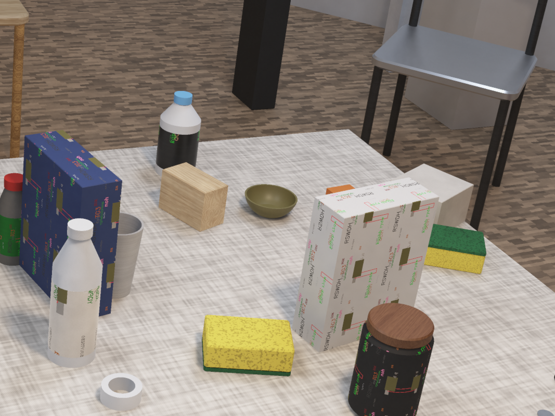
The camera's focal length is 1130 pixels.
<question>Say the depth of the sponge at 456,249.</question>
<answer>1.73 m</answer>
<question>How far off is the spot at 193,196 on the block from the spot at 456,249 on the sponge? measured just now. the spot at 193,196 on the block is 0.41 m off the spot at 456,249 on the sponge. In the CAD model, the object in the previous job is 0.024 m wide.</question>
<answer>0.41 m</answer>
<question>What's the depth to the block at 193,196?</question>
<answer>1.72 m</answer>
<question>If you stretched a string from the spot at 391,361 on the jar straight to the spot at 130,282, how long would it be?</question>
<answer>0.41 m</answer>
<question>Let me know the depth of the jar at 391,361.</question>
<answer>1.32 m</answer>
